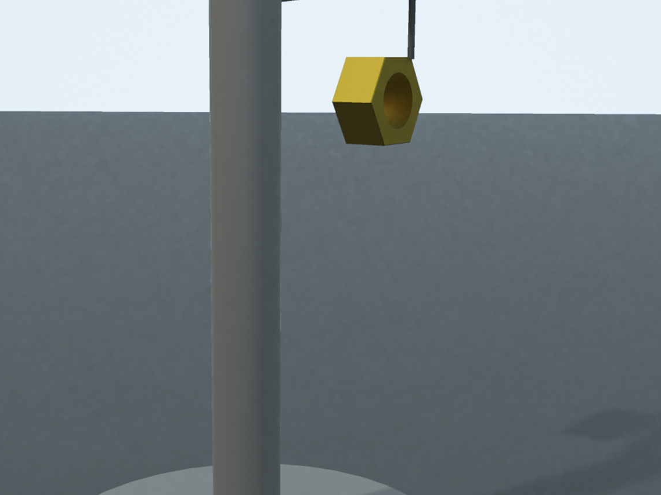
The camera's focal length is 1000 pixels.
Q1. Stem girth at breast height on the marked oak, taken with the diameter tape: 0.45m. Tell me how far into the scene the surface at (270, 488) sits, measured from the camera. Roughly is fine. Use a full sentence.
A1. Measured from the camera, the surface at (270, 488) is 0.31m away.

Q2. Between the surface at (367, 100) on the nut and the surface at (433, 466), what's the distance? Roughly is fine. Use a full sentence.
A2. The Euclidean distance from the surface at (367, 100) on the nut to the surface at (433, 466) measures 0.16m.

